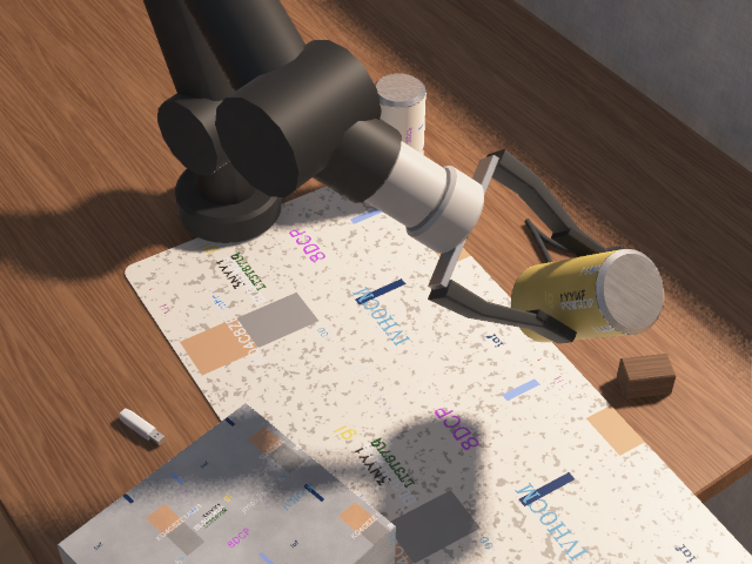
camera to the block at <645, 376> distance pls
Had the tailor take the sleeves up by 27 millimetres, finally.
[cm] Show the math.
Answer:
Real size ≈ 5.0 cm
Edge pixels: (617, 379), (673, 373)
Apparent size = √((673 − 617)² + (379 − 373)²) = 56 px
Focal length ≈ 1270 px
Depth = focal length × real size / apparent size = 1270 × 5.0 / 56 = 113.4 cm
